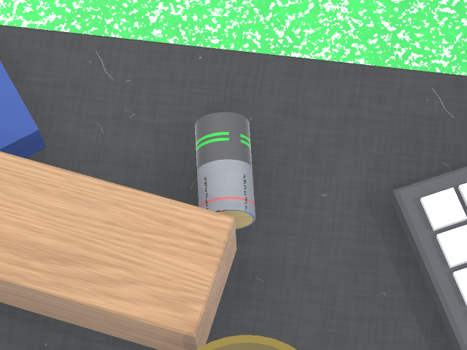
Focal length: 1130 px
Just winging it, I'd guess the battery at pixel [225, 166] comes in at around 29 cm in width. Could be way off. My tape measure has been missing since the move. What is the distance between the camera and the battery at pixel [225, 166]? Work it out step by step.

Physical size ≈ 2.5 cm
Edges: (197, 172), (251, 169)
Size in the image = √((251 − 197)² + (172 − 169)²) = 54 px
Depth = focal length × physical size ÷ size in the image = 1130 × 2.5 ÷ 54 = 52.3 cm
